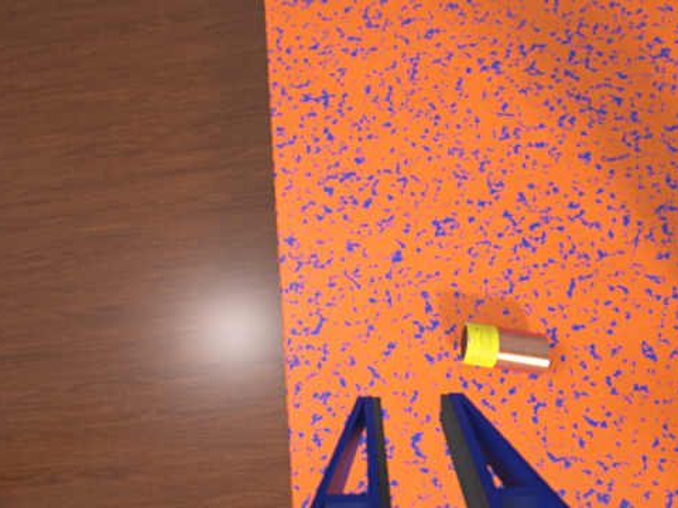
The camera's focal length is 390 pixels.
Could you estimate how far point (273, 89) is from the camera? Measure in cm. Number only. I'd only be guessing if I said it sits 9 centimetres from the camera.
40.5
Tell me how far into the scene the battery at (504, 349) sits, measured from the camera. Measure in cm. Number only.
29.1
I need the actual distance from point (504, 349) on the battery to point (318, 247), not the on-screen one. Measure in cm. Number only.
18
